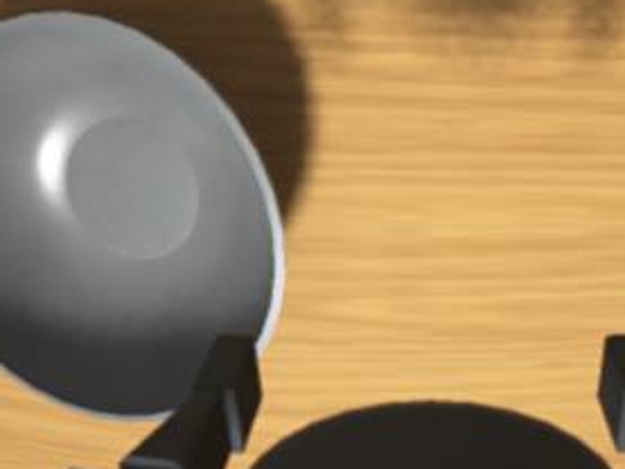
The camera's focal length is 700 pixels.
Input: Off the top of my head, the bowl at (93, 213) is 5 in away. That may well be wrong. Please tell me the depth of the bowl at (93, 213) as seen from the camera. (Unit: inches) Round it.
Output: 11 in
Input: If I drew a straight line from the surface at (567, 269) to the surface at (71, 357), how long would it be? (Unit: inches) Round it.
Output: 8 in
